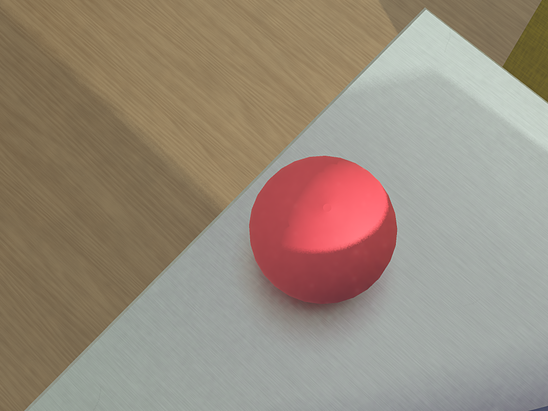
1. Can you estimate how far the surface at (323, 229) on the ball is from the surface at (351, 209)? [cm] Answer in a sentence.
I'd say 1.5 centimetres.
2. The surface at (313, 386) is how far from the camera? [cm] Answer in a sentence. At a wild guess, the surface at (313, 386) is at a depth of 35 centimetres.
It's roughly 37.5 centimetres from the lens.
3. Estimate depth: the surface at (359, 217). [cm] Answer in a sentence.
That's 33.1 centimetres.
